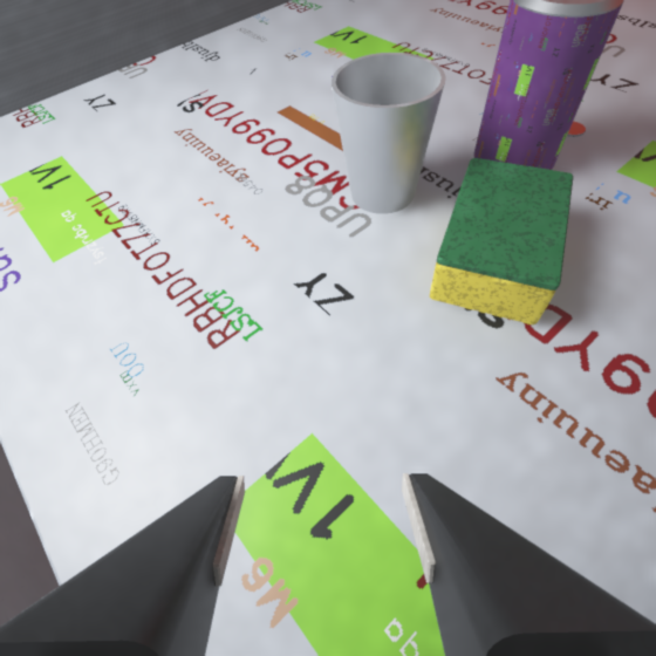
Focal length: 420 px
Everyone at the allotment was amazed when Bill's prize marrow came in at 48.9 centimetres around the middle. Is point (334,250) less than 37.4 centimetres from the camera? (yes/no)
yes
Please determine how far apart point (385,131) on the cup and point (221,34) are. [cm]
approximately 43.2 centimetres
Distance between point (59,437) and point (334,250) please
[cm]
approximately 21.5 centimetres
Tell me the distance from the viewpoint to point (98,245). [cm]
approximately 33.6 centimetres
